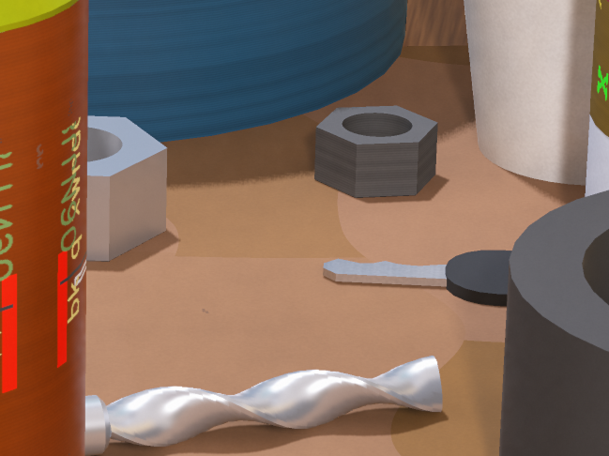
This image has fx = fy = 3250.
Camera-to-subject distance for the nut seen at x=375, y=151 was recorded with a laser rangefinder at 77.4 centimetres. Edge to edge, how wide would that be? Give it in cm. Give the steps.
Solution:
Distance ≈ 77.4 cm (as stated)
Endpoints: (315, 152), (435, 152)
Size in the image = 435 - 315 = 120 px
Actual size = distance · size in the image / focal length = 77.4 · 120 / 3250 = 2.9 cm
